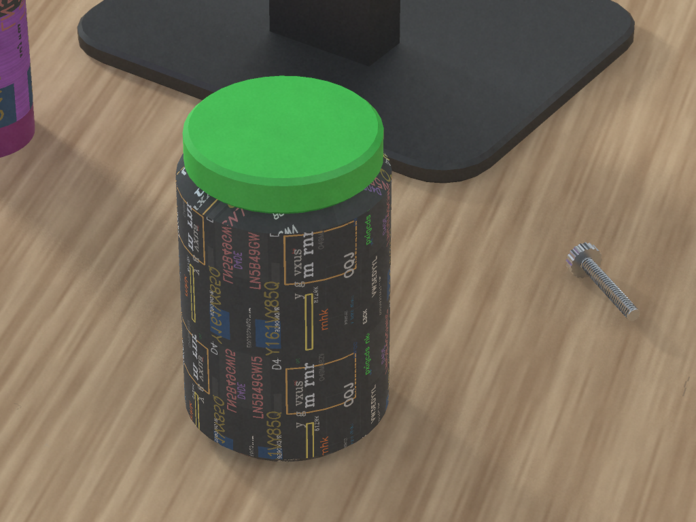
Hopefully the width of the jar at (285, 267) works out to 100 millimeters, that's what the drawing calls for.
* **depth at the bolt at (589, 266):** 1134 millimeters
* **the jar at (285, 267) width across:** 77 millimeters
